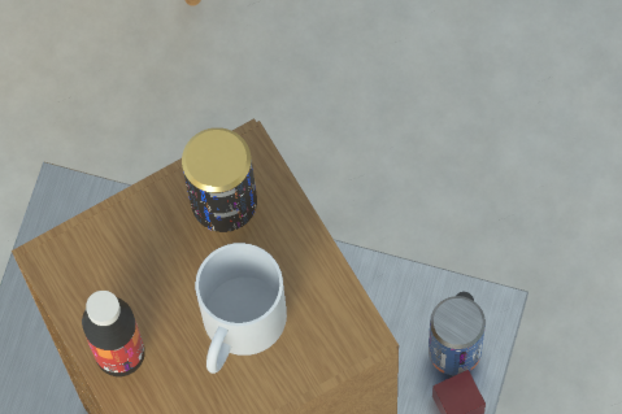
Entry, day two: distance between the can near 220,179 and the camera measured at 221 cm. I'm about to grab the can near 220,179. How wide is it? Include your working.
Depth = 221.0 cm (as stated)
Edge pixels: (187, 186), (252, 173)
Size in pixels = √((252 - 187)² + (186 - 173)²) = 66 px
Focal length ≈ 2330 px
Physical size = depth · size in pixels / focal length = 221.0 · 66 / 2330 = 6.3 cm
